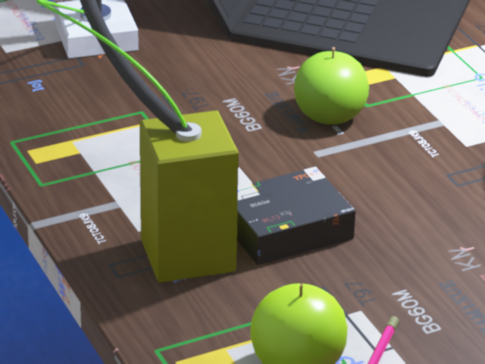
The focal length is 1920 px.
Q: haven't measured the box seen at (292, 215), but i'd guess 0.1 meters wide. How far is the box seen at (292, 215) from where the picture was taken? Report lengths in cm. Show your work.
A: True span ≈ 9.2 cm
Endpoints: (237, 228), (344, 199)
Apparent span = √((344 - 237)² + (228 - 199)²) = 111 px
Depth = focal length × true span / apparent span = 1920 × 9.2 / 111 = 159.1 cm
